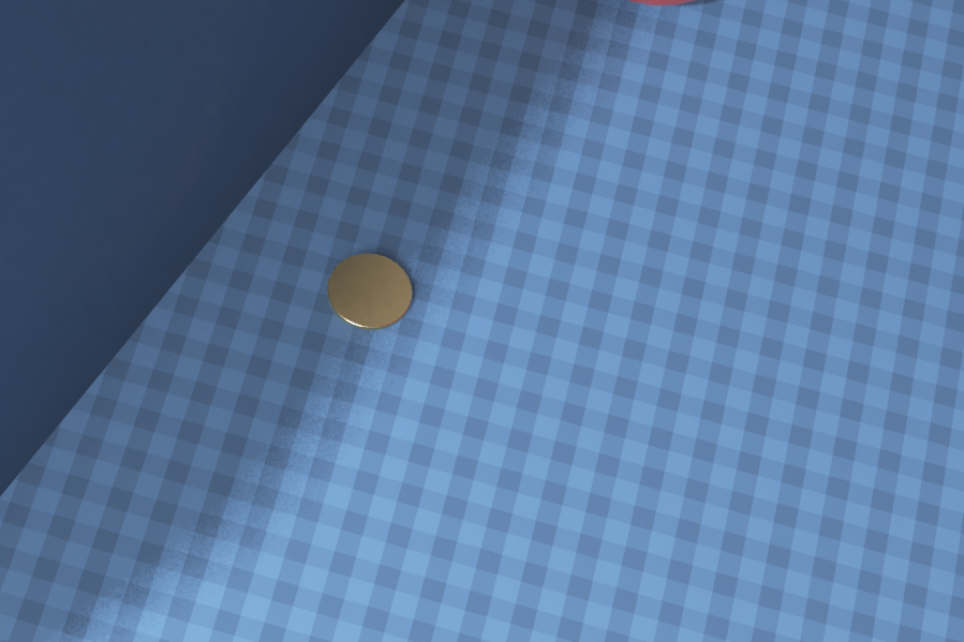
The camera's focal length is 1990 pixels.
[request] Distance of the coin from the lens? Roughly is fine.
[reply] 23 inches
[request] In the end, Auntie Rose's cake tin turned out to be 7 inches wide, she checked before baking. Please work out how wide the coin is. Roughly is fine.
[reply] 1 inch
